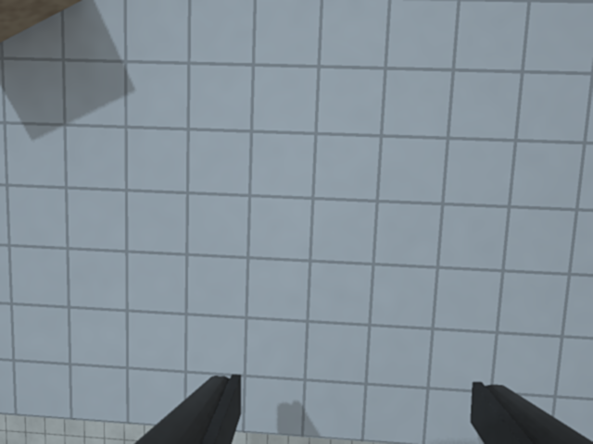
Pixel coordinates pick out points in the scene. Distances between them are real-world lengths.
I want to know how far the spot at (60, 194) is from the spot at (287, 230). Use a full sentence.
The straight-line distance between the spot at (60, 194) and the spot at (287, 230) is 70 mm.
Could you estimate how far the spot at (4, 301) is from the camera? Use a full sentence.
The distance between the lens and the spot at (4, 301) is 131 mm.
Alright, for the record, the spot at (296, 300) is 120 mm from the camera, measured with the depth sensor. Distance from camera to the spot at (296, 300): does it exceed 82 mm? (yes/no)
Yes.
